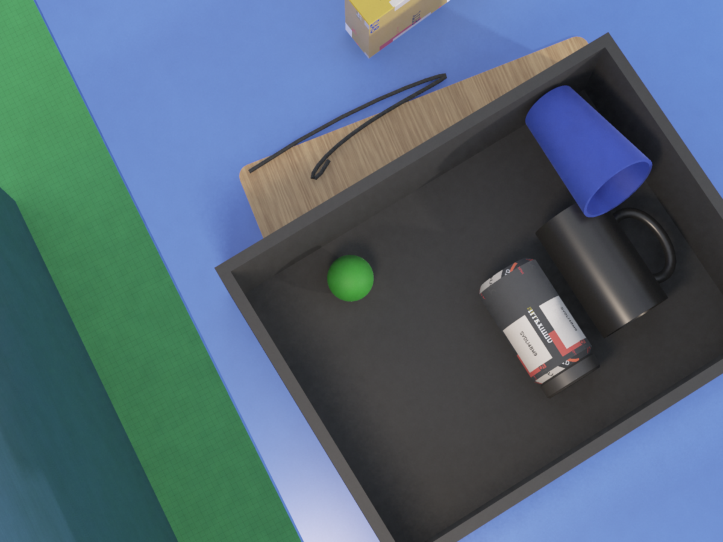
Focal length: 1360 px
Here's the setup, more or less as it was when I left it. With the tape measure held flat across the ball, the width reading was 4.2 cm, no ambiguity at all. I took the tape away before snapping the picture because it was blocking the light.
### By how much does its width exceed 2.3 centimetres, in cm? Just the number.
1.9

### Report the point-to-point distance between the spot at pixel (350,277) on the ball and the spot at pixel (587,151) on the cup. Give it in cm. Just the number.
24.1

